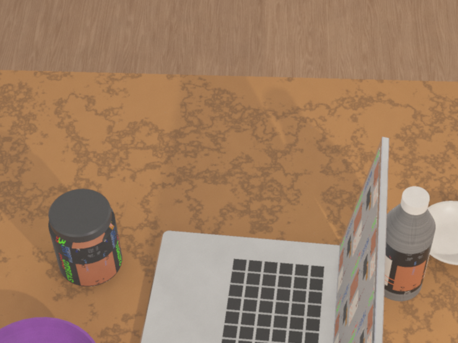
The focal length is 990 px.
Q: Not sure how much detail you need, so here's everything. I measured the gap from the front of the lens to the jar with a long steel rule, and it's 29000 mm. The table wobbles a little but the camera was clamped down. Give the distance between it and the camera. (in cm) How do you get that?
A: 29000 mm can't be right, so I'll go by the picture.
Actual size ≈ 12.0 cm
Edges: (75, 189), (94, 285)
Size in pixels = √((94 − 75)² + (285 − 189)²) = 98 px
Depth = focal length × actual size / size in pixels = 990 × 12.0 / 98 = 121.2 cm
